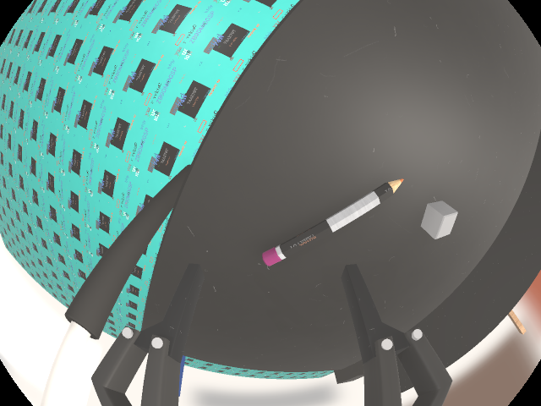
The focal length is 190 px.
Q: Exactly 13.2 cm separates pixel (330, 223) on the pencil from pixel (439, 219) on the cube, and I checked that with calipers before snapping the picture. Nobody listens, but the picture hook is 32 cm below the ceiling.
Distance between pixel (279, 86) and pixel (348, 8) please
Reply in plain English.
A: The straight-line distance between pixel (279, 86) and pixel (348, 8) is 9.4 cm.
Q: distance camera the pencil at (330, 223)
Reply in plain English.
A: Measured from the camera, the pencil at (330, 223) is 16 cm away.
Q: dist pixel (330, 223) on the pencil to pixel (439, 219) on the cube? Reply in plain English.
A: In the real scene, pixel (330, 223) on the pencil and pixel (439, 219) on the cube are separated by 13.2 cm, point to point.
